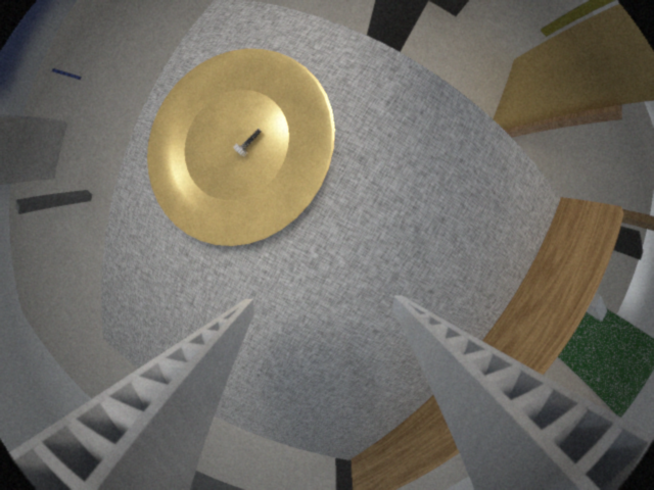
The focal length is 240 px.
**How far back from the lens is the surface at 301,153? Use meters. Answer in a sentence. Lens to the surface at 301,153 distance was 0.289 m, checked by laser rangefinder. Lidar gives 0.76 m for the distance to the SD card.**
The camera is 0.289 m from the surface at 301,153.

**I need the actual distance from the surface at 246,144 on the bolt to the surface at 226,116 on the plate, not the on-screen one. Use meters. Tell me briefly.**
0.063 m

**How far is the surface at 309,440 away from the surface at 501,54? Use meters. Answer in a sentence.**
I get 2.385 m.

